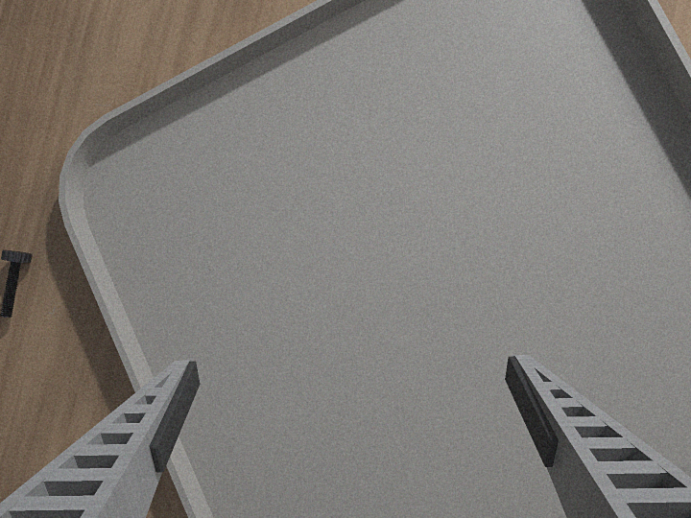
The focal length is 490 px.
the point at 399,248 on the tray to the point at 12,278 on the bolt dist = 21.8cm
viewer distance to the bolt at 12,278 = 27.5cm
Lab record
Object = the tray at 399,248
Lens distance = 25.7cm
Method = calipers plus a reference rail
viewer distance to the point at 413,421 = 25.3cm
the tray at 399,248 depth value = 25.7cm
